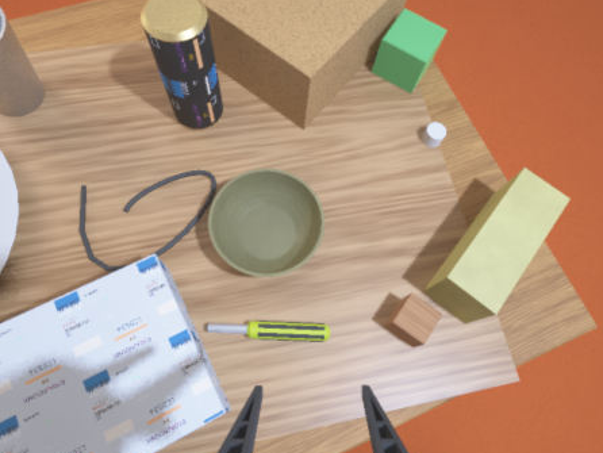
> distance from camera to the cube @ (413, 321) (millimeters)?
378
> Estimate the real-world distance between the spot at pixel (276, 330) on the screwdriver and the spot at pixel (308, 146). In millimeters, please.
201
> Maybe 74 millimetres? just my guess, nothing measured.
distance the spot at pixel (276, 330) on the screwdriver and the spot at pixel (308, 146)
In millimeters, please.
201
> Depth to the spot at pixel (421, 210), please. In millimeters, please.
452
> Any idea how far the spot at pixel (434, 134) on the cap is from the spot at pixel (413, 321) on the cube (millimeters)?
207
